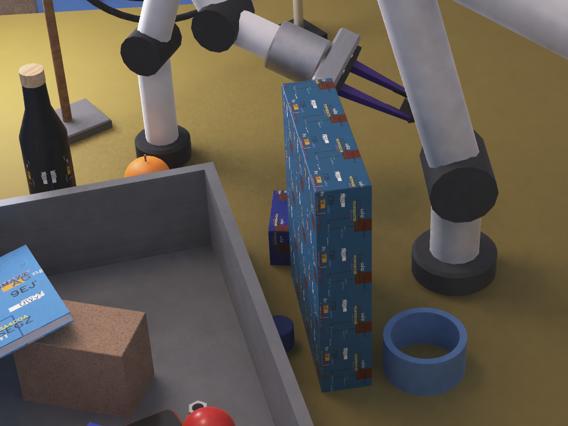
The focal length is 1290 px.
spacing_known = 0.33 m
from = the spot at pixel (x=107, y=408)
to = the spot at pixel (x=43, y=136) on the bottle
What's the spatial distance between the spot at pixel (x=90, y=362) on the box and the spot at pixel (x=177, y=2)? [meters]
0.45 m
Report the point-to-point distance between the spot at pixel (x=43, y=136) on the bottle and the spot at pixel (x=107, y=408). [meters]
0.33 m
